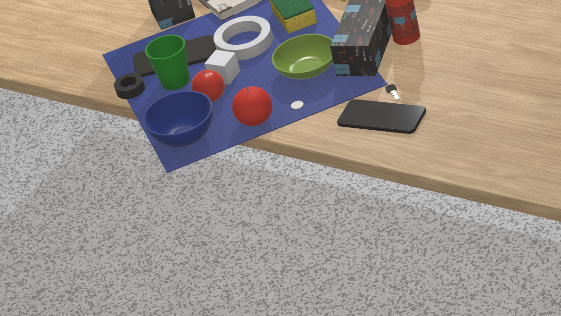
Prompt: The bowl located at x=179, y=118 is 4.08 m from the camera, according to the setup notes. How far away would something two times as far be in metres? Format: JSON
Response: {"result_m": 8.16}

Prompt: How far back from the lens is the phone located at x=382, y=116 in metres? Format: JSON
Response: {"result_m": 3.94}

